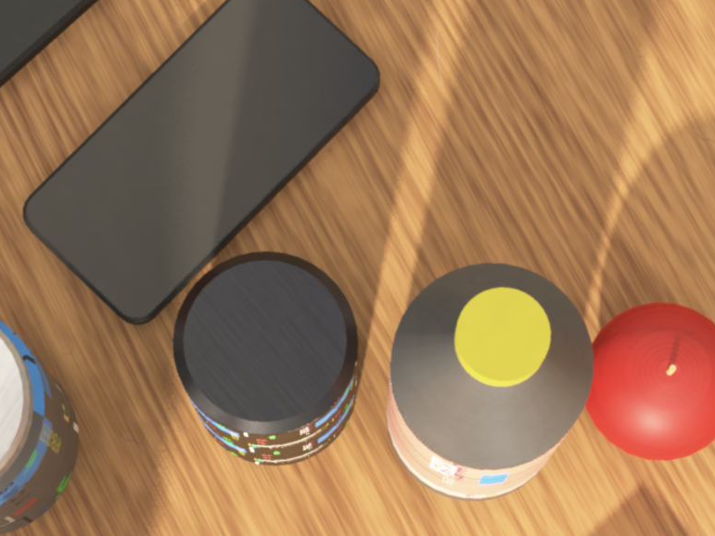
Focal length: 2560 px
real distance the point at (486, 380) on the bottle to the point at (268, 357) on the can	4.7 inches
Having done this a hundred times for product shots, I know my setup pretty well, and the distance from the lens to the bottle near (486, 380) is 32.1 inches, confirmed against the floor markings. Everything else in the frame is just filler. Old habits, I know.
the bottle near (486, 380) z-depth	32.1 inches
